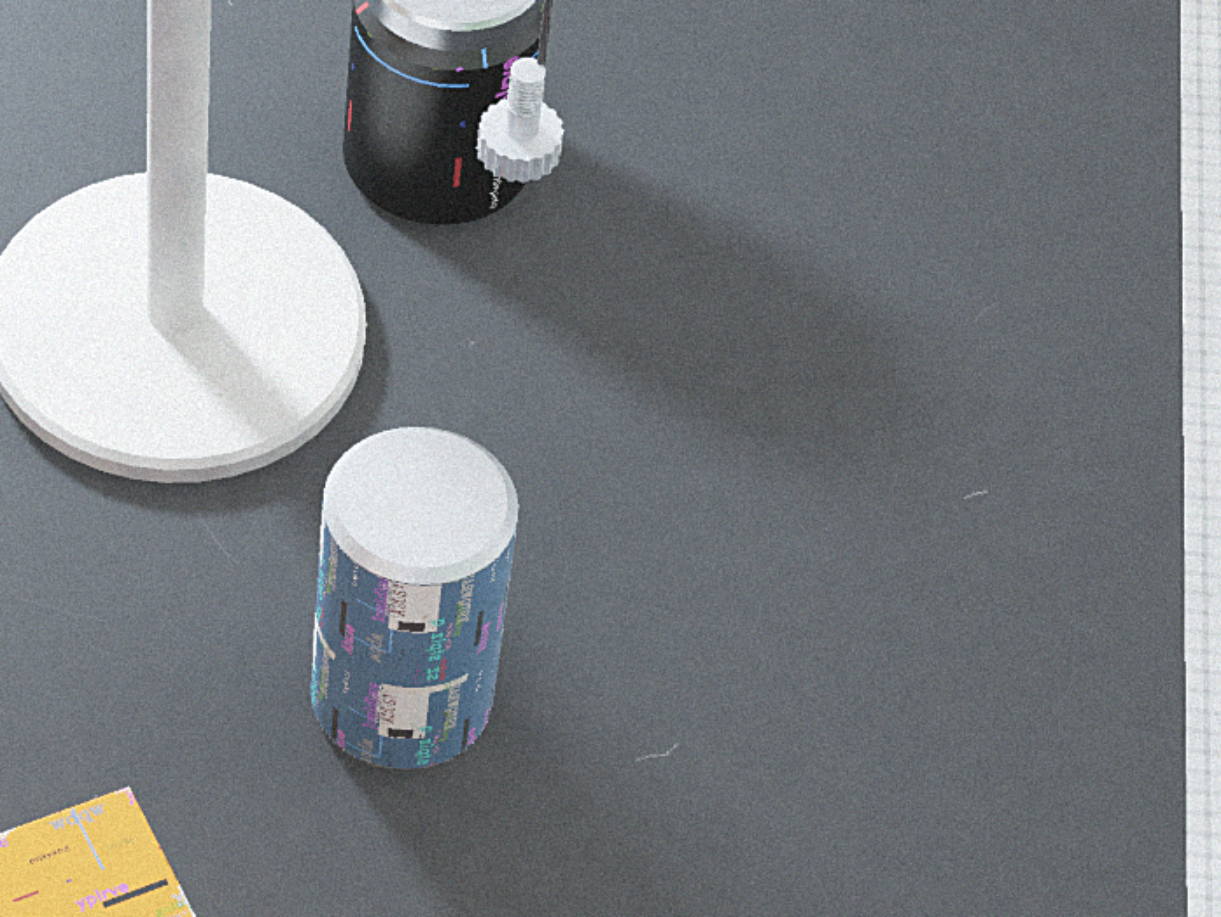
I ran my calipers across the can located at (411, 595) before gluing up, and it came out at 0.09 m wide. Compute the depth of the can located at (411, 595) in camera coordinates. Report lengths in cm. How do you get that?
Actual size: about 9.0 cm (given)
Edges: (316, 592), (505, 604)
Apparent size = sqrt((505 - 316)^2 + (604 - 592)^2) = 189 px
Focal length: about 3990 px
Depth = focal length * actual size / apparent size = 3990 * 9.0 / 189 = 190.0 cm
